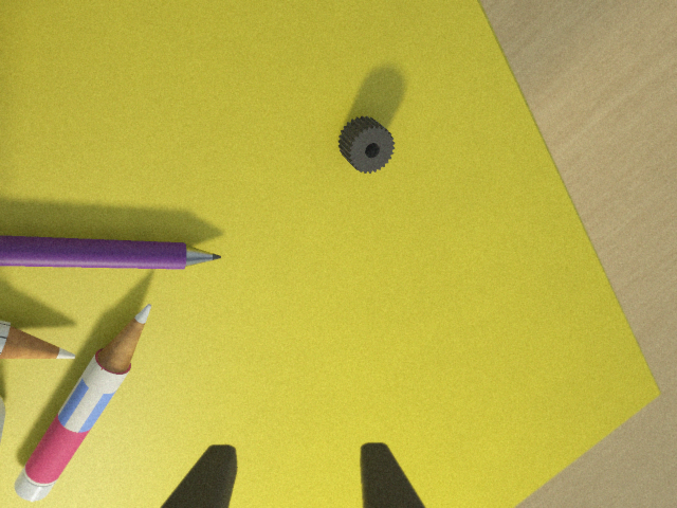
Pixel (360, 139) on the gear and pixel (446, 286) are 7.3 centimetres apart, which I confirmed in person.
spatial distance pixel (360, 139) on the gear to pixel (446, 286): 7.3 centimetres.
